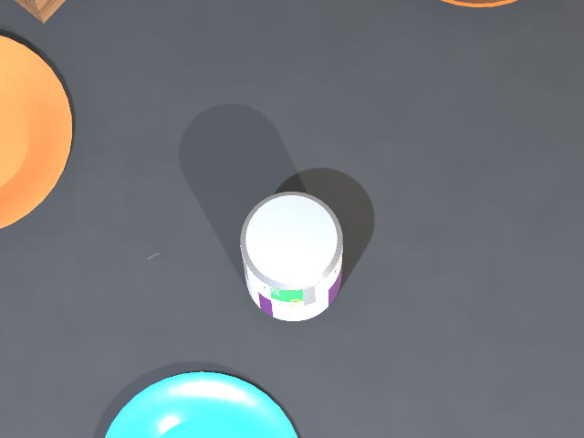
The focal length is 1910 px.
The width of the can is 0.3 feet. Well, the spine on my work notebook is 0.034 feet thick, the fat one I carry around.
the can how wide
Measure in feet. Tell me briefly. 0.3 feet
